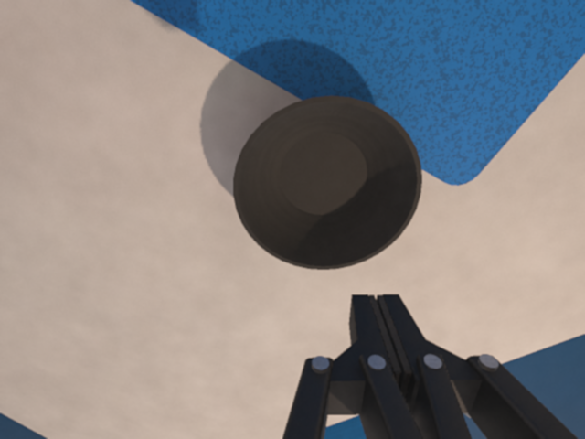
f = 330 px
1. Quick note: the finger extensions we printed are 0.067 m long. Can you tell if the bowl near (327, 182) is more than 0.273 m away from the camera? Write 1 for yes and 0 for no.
0
